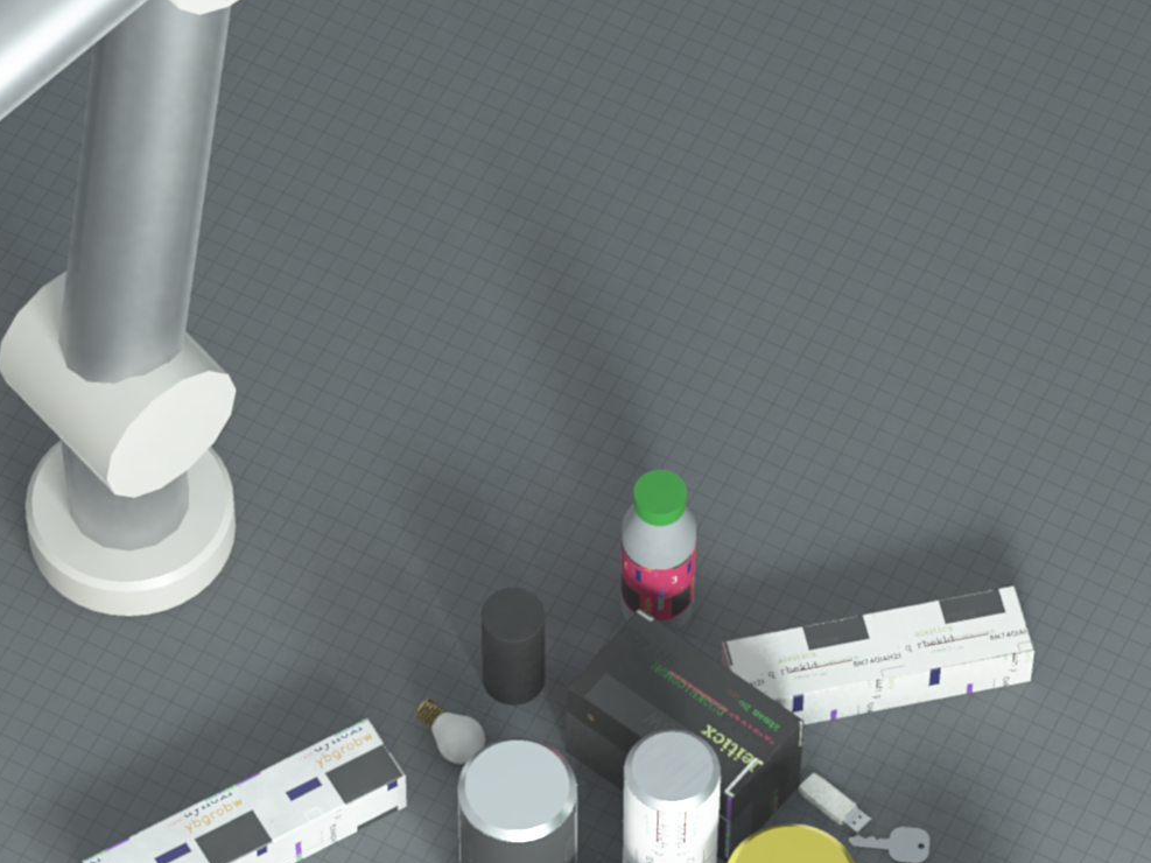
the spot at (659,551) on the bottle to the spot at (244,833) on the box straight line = 0.29 meters
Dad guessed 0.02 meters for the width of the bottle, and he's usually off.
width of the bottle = 0.04 meters
